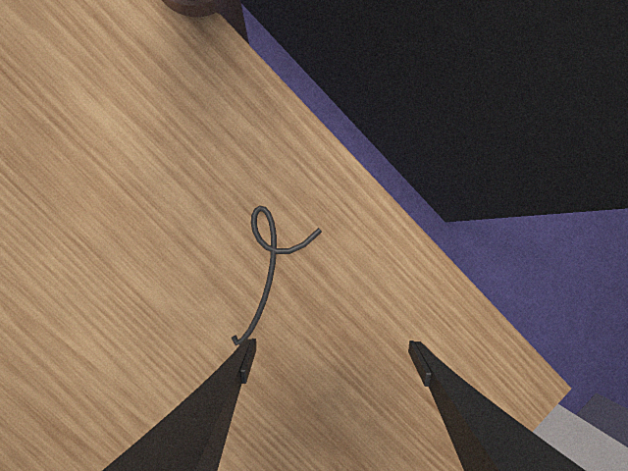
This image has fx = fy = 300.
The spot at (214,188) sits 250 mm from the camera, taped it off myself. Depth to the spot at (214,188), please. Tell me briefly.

The distance from the camera to the spot at (214,188) is 250 mm.

